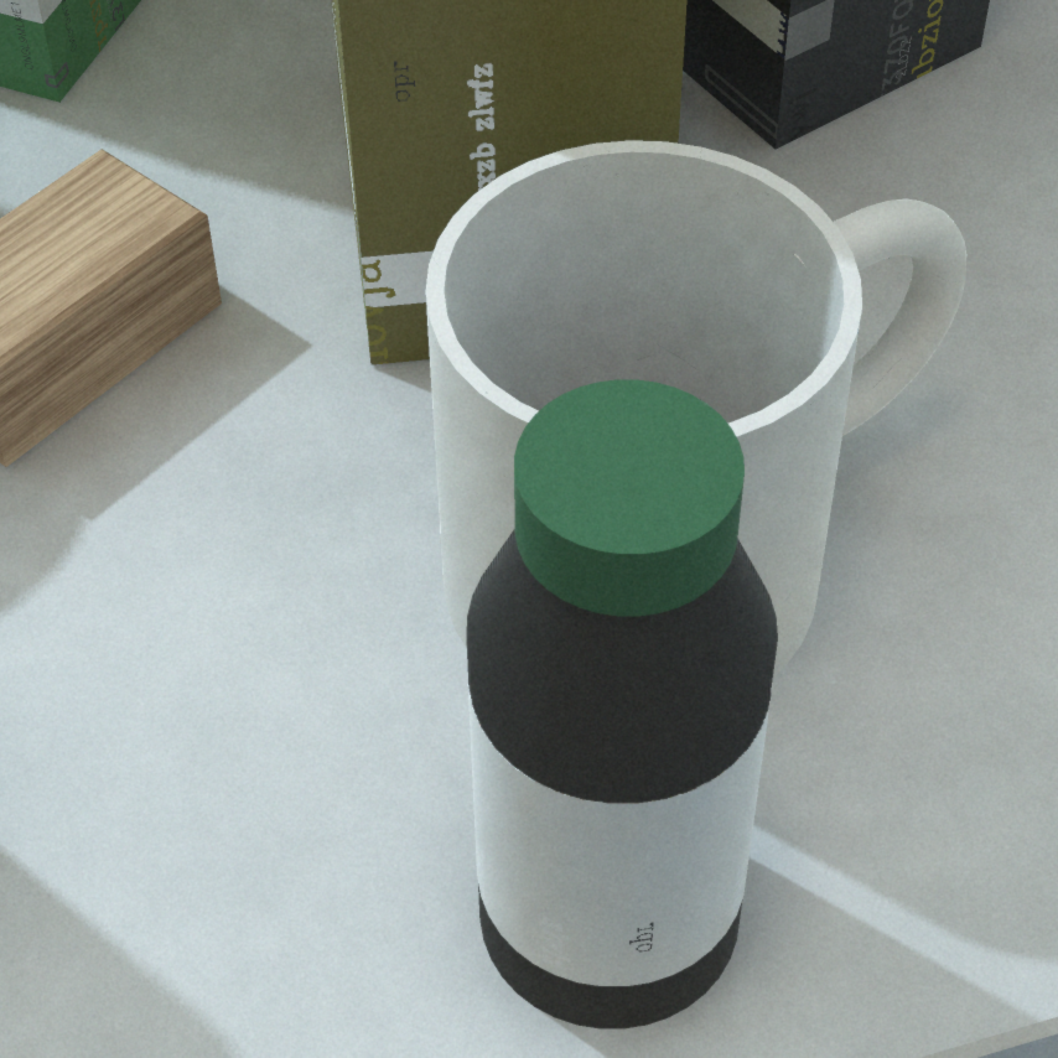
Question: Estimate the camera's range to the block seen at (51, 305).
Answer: 430 mm.

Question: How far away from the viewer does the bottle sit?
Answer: 297 mm.

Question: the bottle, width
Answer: 42 mm.

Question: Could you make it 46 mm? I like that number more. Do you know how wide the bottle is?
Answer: 42 mm.

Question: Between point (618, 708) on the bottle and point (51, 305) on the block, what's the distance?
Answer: 183 mm.

